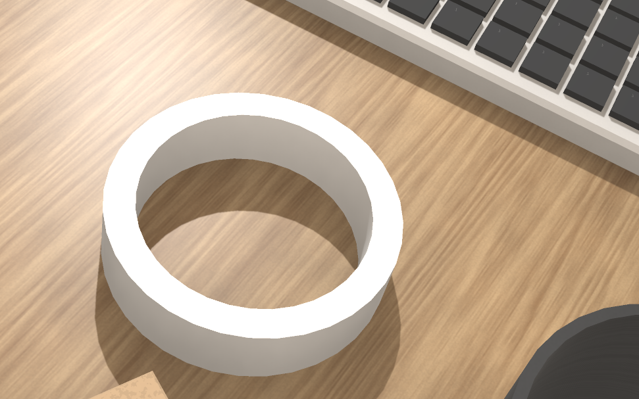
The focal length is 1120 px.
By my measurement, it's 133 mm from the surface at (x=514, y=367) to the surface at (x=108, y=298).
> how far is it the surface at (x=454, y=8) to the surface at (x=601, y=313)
206 mm
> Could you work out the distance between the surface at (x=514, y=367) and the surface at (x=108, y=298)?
133 mm
